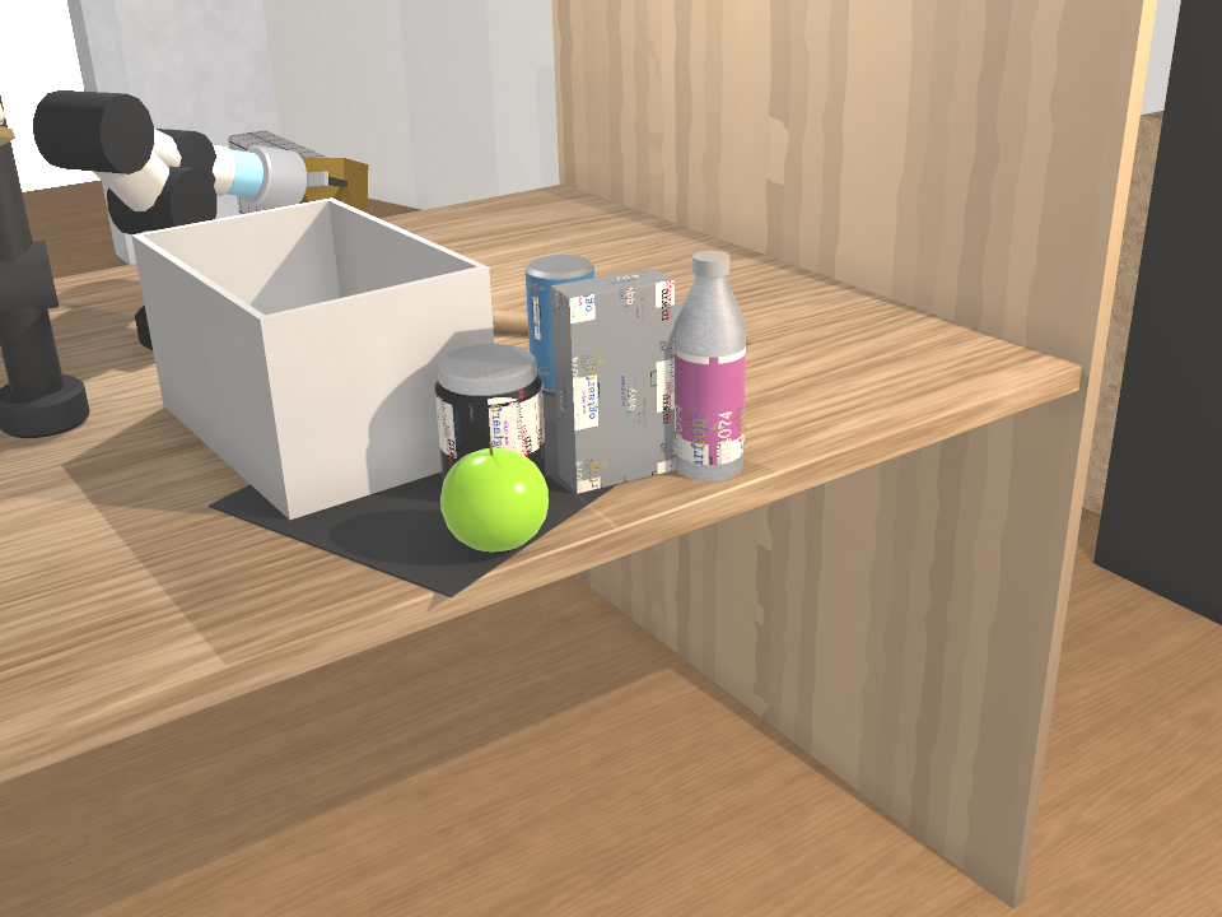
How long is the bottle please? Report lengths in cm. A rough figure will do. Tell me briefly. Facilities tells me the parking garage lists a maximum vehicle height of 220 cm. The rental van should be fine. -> Roughly 19 cm at its longest.
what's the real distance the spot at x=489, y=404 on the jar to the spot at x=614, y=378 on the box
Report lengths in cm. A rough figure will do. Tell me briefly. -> I get 10 cm.
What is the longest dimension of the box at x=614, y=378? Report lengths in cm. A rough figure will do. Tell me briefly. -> It comes to about 17 cm.
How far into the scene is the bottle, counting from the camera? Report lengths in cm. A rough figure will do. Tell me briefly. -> 106 cm or so.
